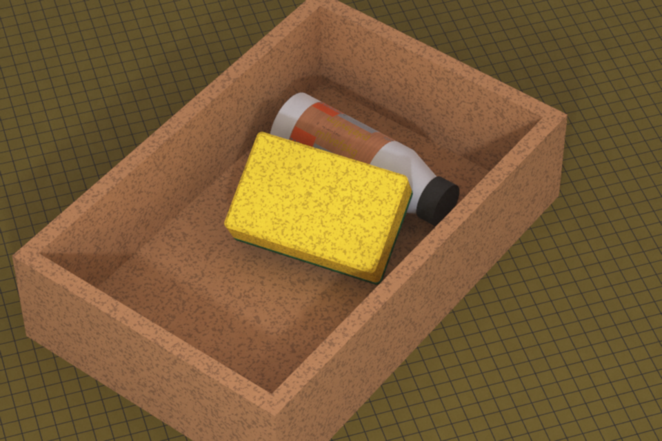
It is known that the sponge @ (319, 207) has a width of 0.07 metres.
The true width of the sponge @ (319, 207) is 0.07 metres.
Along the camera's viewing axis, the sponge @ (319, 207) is 1.3 metres out.
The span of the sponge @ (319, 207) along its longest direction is 0.11 metres.
